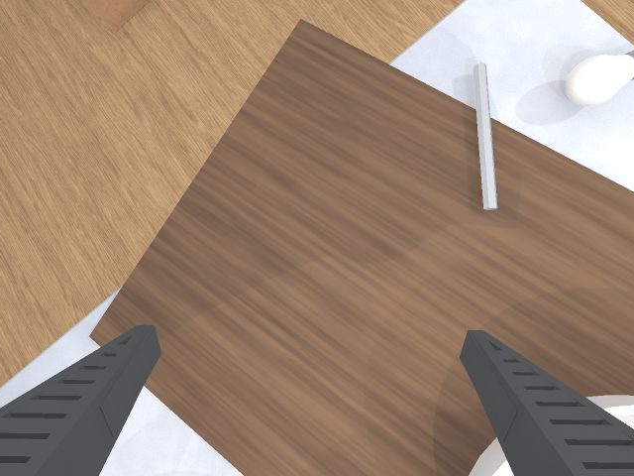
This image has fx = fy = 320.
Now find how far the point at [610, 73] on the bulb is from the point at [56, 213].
153.4 cm.
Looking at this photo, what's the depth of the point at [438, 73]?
19.4 cm.
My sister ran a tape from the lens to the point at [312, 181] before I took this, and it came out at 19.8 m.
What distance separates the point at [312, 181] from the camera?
I think there's been a mix-up: it looks like 19.8 cm, not 19.8 m.
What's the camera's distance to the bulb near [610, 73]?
15.6 cm.
